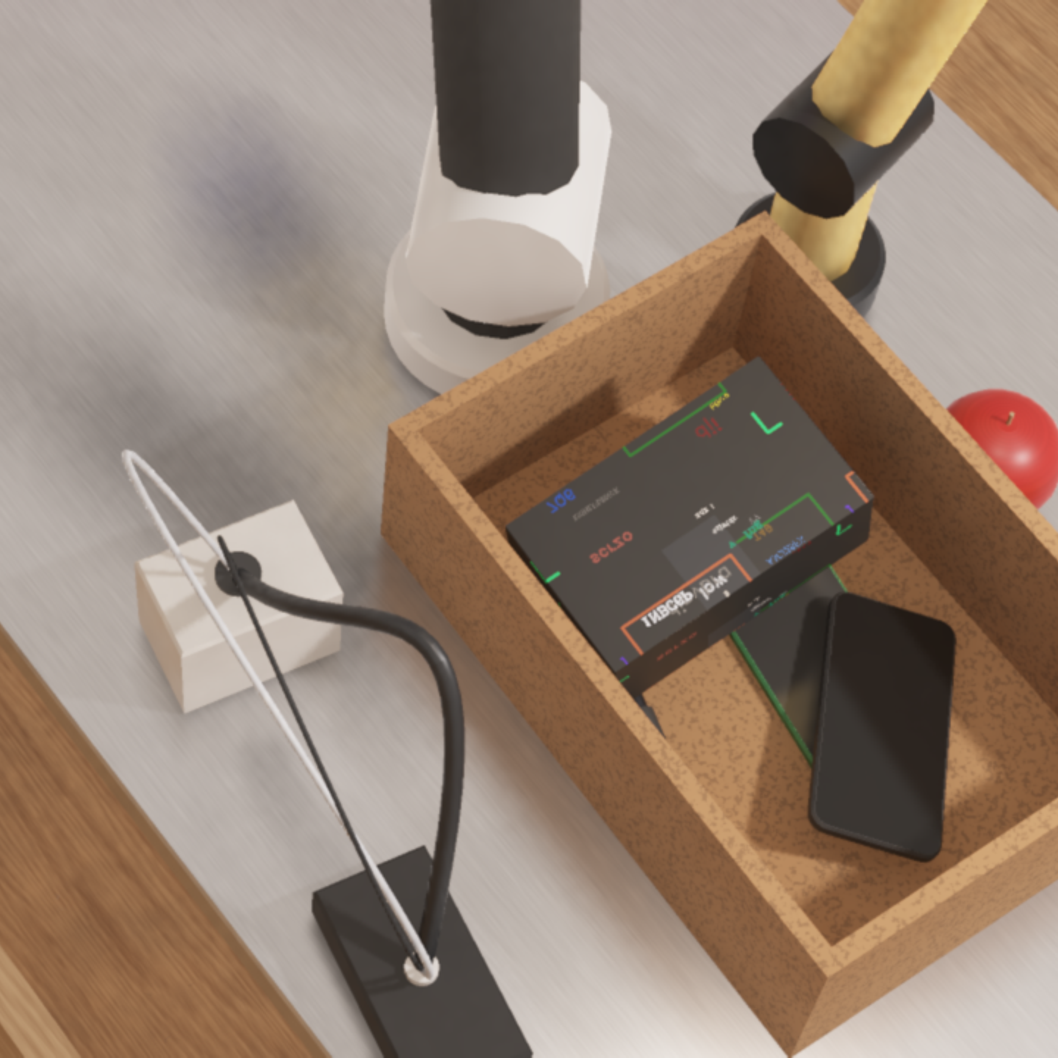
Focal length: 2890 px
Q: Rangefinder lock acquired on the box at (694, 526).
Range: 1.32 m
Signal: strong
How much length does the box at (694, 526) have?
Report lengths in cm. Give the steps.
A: Depth = 132.0 cm, as given
Endpoints: (565, 615), (826, 438)
Size in the image = sqrt((826 - 565)^2 + (615 - 438)^2) = 315 px
Physical size = depth * size in the image / focal length = 132.0 * 315 / 2890 = 14.4 cm
